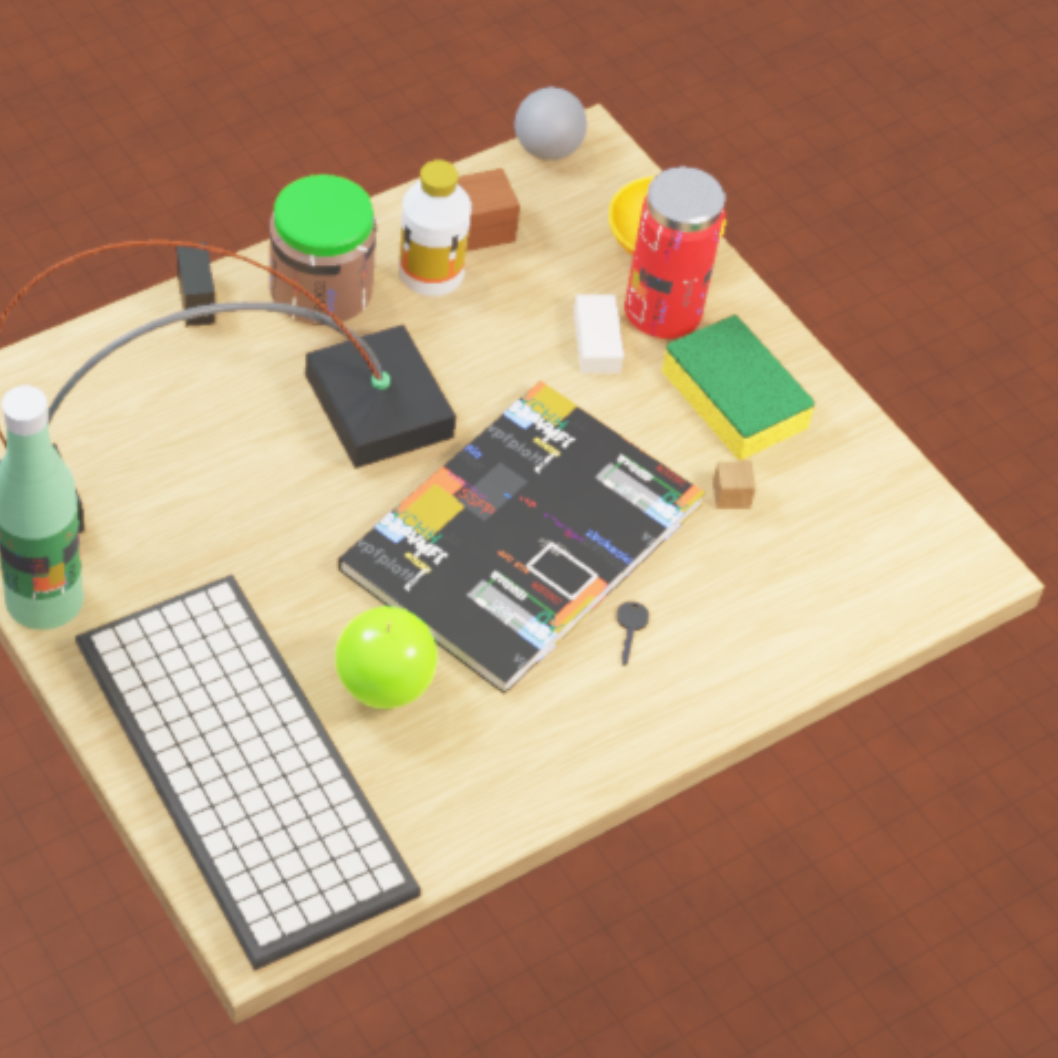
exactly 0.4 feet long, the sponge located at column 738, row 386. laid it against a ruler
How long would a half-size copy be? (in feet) 0.2 feet
